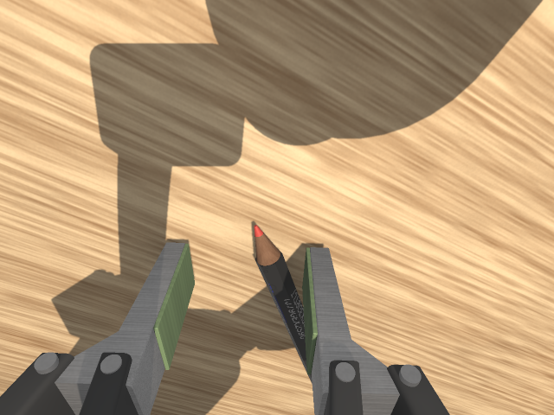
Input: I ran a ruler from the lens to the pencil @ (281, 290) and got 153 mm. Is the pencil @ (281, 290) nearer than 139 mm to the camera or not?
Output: No
